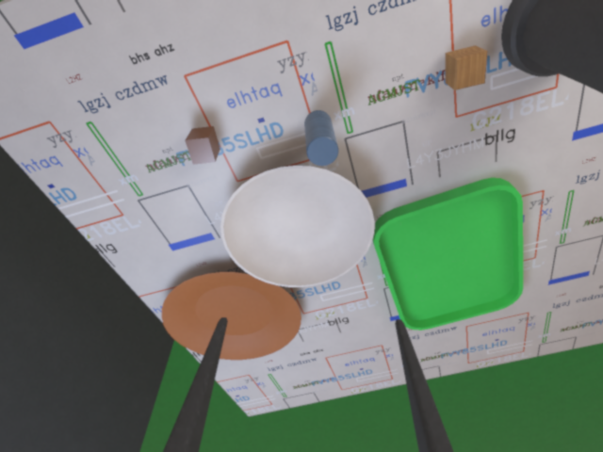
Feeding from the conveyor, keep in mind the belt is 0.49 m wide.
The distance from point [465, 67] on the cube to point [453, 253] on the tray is 0.254 m.
